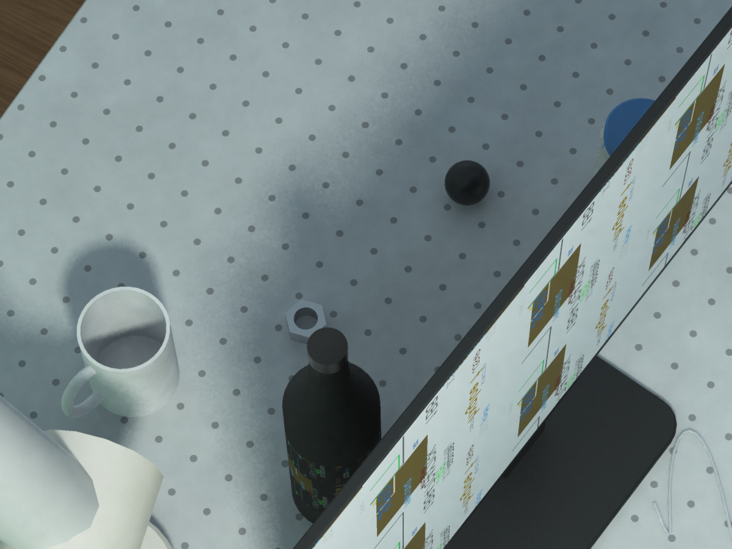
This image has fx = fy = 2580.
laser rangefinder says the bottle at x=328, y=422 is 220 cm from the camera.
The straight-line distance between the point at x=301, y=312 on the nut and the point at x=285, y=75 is 27 cm.
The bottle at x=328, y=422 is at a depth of 220 cm.
